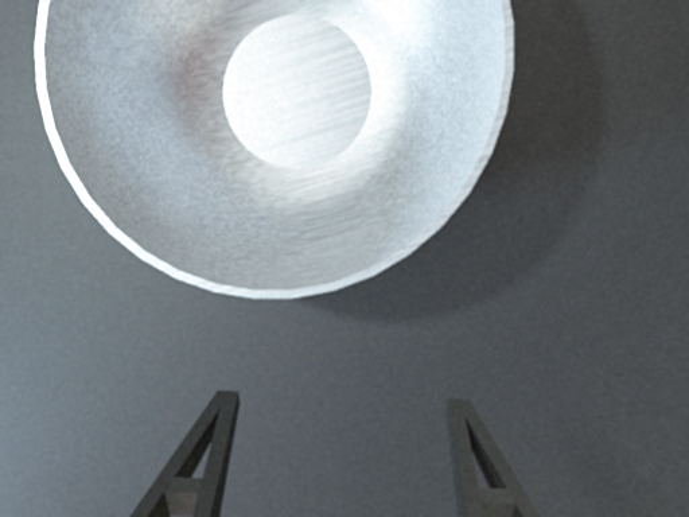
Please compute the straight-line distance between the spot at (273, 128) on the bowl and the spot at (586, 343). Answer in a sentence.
The spot at (273, 128) on the bowl and the spot at (586, 343) are 7.1in apart.

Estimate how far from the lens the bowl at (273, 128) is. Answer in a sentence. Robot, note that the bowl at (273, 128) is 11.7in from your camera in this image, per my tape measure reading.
Seen from the camera, the bowl at (273, 128) lies at a depth of 11.7in.

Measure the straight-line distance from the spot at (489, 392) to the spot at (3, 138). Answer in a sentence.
The distance from the spot at (489, 392) to the spot at (3, 138) is 10.7in.

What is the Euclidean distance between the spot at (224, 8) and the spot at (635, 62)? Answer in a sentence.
A string stretched from the spot at (224, 8) to the spot at (635, 62) would measure 7.5in.

